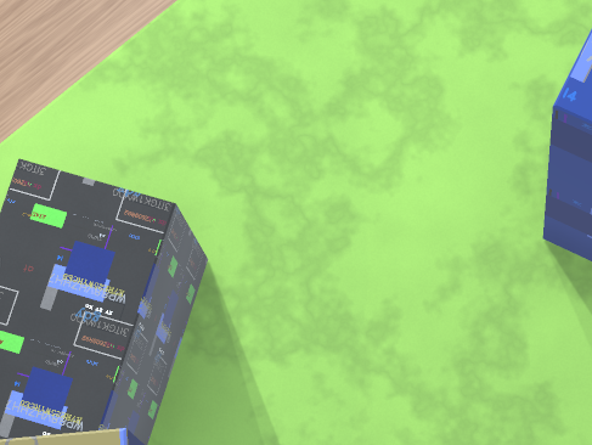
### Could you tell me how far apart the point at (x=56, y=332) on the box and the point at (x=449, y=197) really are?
190 mm

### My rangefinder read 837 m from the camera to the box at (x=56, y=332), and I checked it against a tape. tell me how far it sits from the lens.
It looks closer to 837 mm, so I'd double-check that 837 m.

